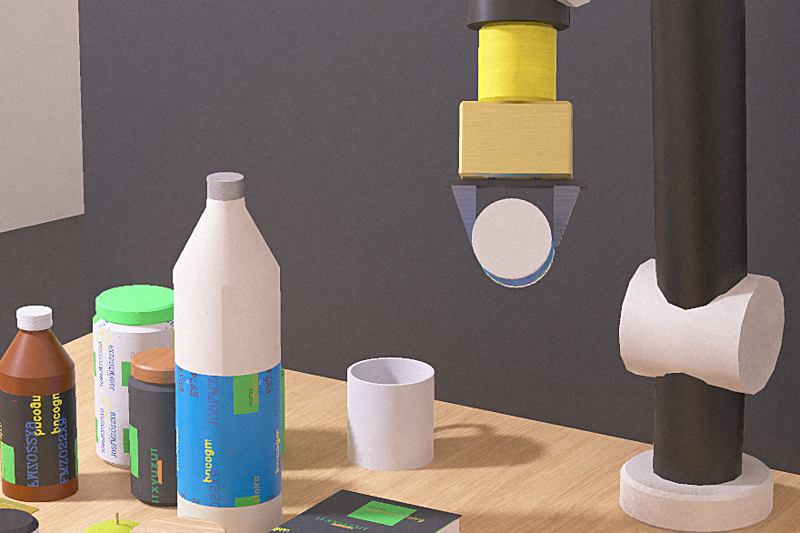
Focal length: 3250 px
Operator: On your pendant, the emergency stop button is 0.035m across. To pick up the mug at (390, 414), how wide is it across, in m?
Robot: 0.08m
